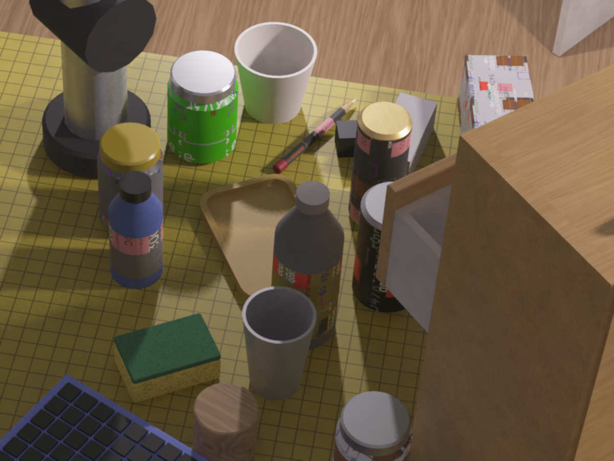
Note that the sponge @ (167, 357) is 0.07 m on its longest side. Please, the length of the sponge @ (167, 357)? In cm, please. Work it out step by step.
Real size ≈ 7.0 cm, as given
Answer: 7.0 cm
